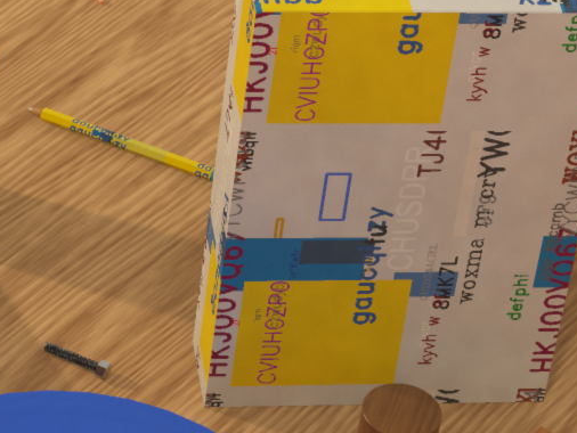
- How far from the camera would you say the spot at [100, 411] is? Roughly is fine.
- 1.8 metres
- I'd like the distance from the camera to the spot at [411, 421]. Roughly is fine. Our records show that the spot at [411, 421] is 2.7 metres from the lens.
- 2.7 metres
